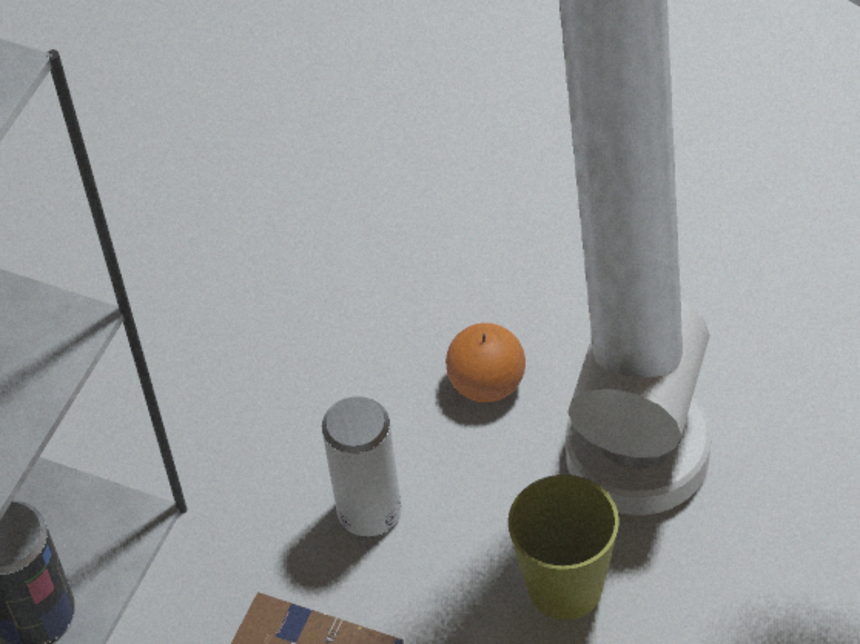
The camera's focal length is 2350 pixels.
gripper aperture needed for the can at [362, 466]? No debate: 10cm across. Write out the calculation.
True size ≈ 10.0 cm (from the question)
There's nothing to calculate: the width is 10.0 cm.
